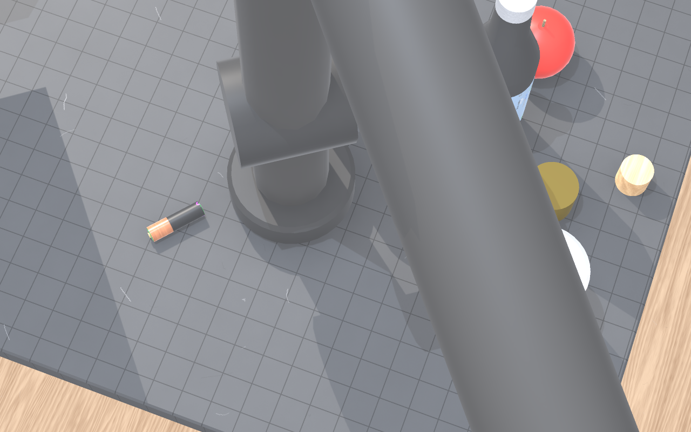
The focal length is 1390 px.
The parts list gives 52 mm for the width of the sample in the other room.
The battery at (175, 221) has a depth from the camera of 1201 mm.
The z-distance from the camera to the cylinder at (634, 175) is 1209 mm.
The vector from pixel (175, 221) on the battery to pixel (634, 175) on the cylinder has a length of 400 mm.
